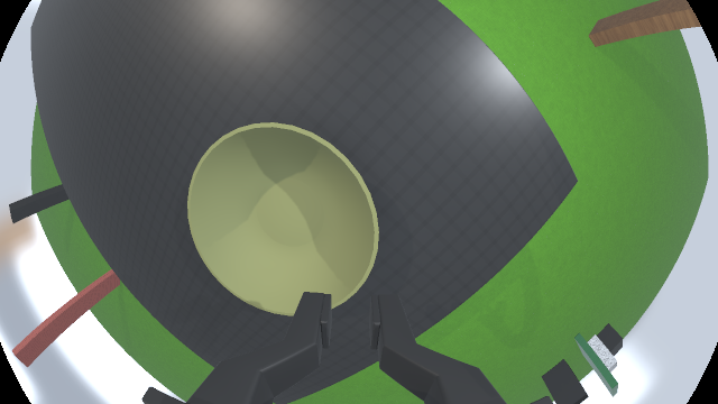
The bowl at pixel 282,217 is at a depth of 0.209 m.
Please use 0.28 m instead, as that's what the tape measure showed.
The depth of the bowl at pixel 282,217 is 0.28 m.
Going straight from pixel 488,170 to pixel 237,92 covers 0.318 m.
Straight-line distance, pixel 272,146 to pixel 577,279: 2.764 m.
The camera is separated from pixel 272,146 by 0.232 m.
